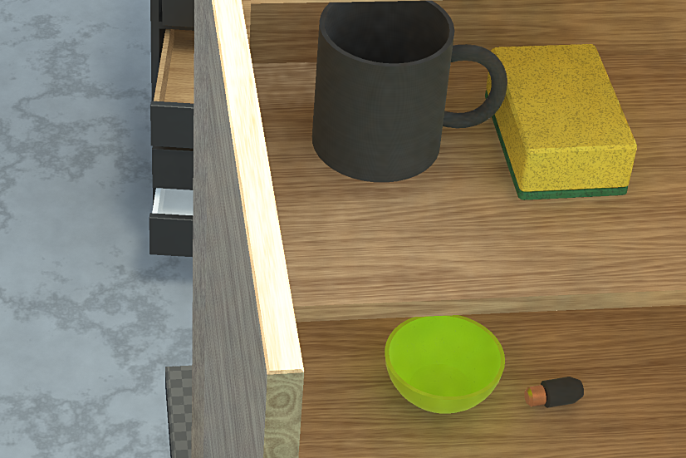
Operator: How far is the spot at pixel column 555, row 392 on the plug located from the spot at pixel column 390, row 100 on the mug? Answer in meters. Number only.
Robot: 0.303
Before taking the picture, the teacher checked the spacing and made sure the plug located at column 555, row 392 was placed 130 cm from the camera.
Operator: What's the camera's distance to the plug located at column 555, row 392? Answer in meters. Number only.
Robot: 1.3
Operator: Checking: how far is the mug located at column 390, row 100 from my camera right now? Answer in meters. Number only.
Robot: 1.093
